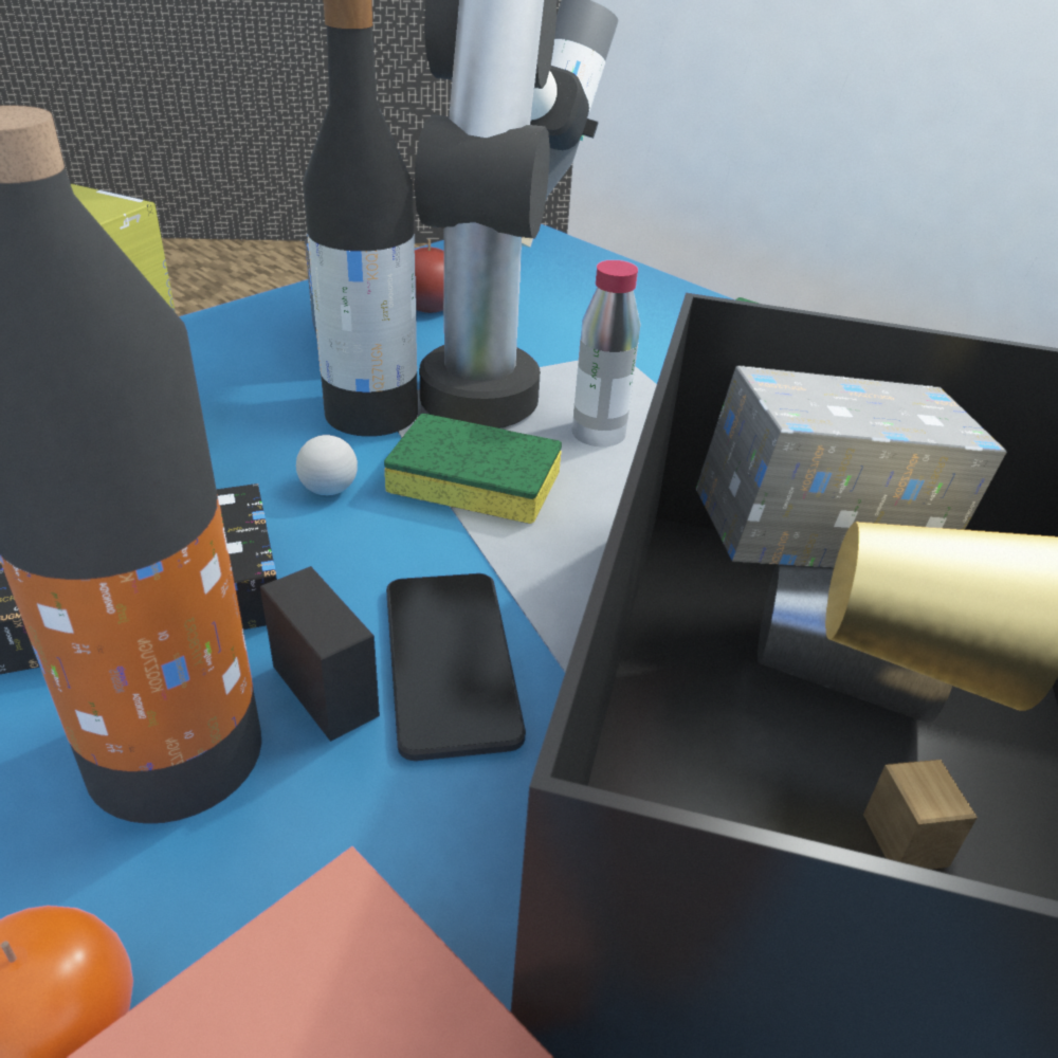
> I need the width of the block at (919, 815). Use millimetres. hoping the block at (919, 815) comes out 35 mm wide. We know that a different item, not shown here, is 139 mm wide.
47 mm
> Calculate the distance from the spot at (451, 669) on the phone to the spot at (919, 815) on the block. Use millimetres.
252 mm
